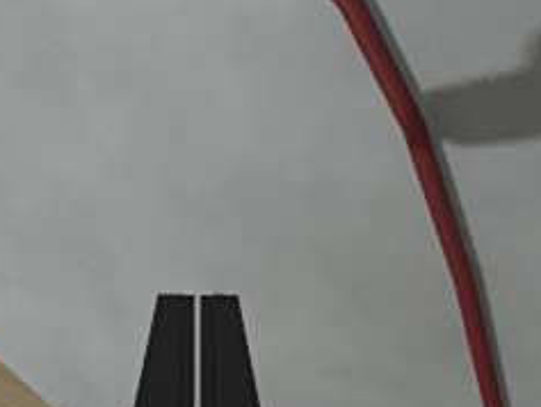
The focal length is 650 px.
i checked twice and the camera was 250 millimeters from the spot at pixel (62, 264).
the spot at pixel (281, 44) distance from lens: 173 millimeters
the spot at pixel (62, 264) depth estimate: 250 millimeters
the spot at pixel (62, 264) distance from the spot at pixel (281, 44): 132 millimeters
